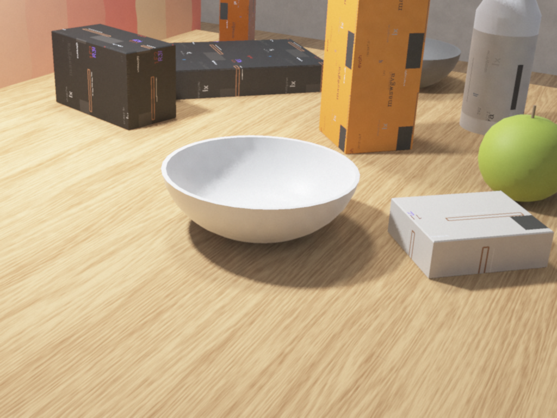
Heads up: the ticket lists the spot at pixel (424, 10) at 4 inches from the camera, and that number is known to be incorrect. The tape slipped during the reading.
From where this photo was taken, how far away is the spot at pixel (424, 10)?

27.2 inches

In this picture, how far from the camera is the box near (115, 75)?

29.3 inches

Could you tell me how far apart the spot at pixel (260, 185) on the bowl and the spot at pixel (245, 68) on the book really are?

11 inches

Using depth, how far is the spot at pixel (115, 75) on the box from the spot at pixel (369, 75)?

9.3 inches

